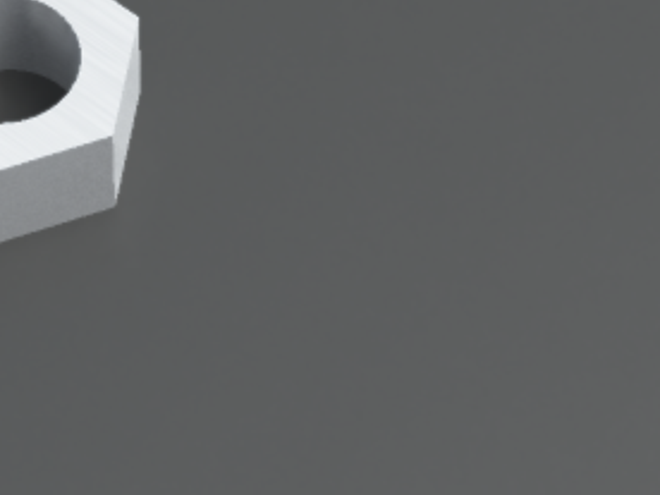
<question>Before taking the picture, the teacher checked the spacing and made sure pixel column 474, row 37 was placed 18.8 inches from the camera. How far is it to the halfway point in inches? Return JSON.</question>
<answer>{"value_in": 9.4}</answer>
